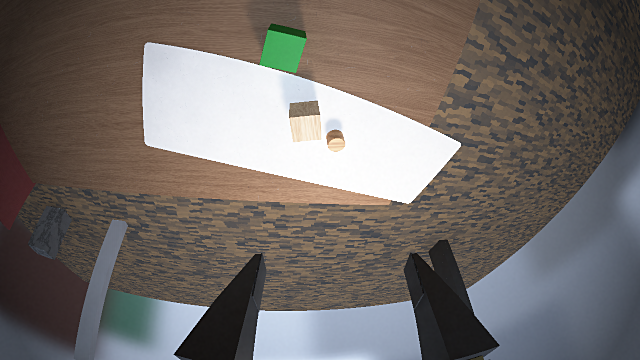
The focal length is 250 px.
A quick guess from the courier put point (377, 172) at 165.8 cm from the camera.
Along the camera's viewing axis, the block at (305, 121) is 36 cm out.
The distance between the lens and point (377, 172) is 51.8 cm.
